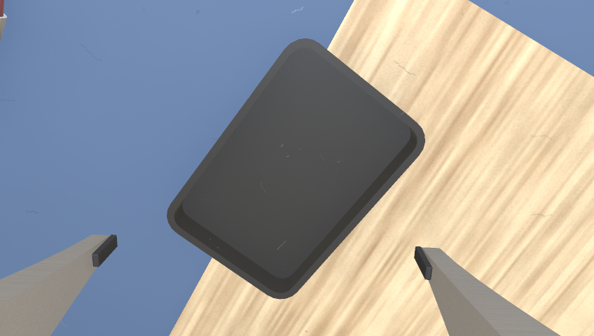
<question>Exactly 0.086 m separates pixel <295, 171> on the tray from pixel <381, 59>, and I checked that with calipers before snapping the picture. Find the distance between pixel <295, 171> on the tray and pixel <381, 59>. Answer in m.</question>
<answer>0.086 m</answer>
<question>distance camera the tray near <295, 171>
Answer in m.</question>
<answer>~0.285 m</answer>
